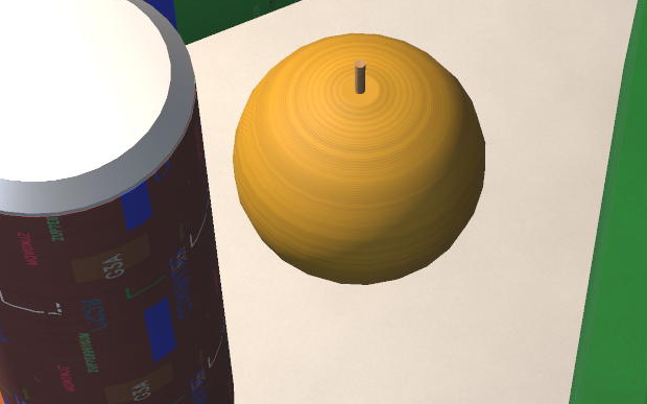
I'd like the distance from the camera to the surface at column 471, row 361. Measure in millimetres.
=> 437 millimeters
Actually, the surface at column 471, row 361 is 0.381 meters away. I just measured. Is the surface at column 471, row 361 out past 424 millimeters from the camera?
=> no
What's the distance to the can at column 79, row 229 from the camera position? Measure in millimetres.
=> 273 millimeters
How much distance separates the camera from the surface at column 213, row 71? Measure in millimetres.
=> 425 millimeters
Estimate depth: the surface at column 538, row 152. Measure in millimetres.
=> 411 millimeters
